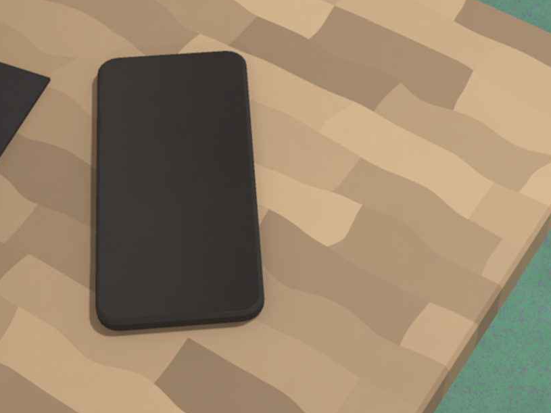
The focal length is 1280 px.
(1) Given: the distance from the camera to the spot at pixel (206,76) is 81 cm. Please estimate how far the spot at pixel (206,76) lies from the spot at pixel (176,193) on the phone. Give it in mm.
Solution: 91 mm
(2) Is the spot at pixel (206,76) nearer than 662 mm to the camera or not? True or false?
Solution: false
